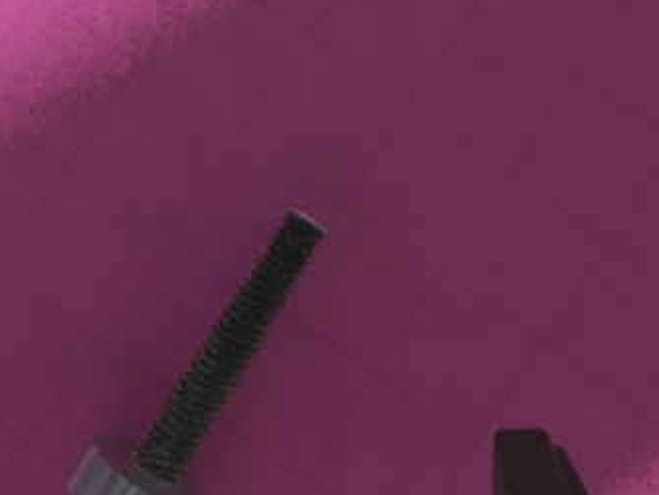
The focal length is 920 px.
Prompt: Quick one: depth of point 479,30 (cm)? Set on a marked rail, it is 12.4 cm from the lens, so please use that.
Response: 12.4 cm

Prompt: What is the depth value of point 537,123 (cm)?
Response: 12.5 cm

